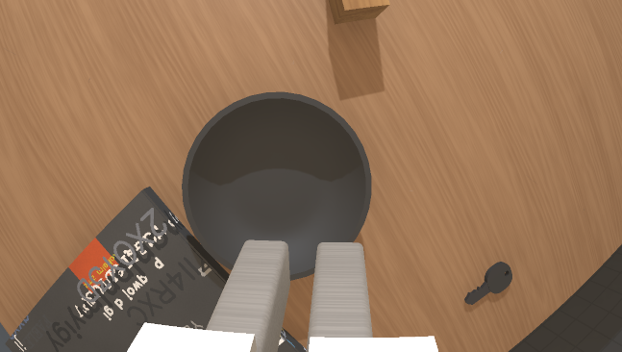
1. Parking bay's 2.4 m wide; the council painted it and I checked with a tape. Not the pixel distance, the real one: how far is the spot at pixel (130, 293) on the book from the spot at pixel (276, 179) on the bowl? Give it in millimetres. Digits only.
100
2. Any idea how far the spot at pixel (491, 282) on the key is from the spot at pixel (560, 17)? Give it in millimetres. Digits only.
196
